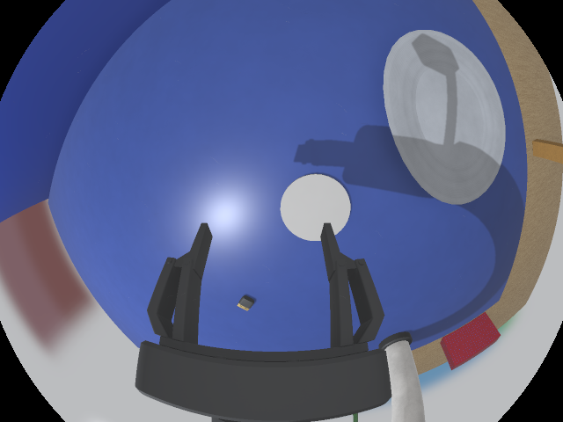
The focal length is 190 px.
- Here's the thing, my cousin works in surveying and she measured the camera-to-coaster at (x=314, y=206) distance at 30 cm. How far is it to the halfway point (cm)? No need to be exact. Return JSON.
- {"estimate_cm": 15}
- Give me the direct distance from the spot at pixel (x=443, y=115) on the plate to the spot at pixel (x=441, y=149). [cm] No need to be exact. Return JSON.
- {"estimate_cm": 6}
